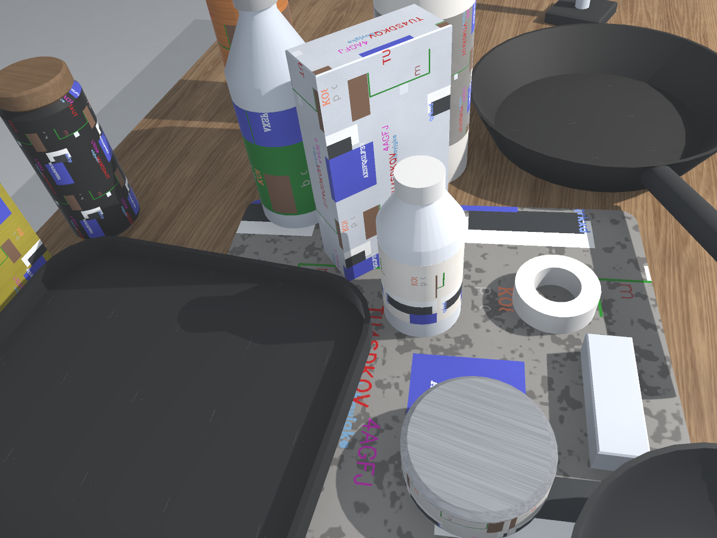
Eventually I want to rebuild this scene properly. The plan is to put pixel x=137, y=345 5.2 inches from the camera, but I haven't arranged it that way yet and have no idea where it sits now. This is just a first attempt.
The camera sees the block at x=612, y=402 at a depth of 13.2 inches.
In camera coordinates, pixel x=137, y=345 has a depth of 16.5 inches.
